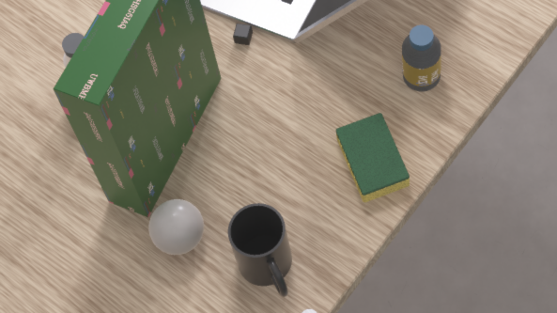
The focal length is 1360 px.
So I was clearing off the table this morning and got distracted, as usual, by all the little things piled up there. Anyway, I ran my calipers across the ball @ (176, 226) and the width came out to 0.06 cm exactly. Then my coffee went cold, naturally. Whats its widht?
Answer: It looks closer to 0.06 meters, so I'd double-check that 0.06 cm.
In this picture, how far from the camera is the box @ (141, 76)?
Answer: around 1.53 meters
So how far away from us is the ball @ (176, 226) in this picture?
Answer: around 1.62 meters
